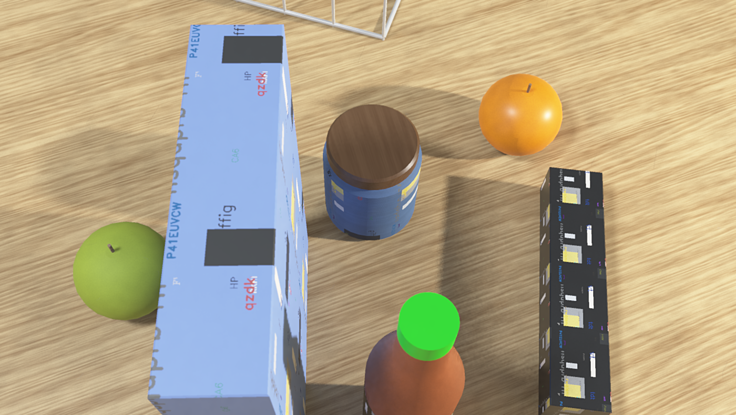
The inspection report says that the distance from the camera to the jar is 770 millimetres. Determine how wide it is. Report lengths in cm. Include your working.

Distance = 77.0 cm, as given
Endpoints: (324, 172), (419, 172)
Apparent size = 419 - 324 = 95 px
Focal length: about 750 px
Physical size = distance * apparent size / focal length = 77.0 * 95 / 750 = 9.8 cm
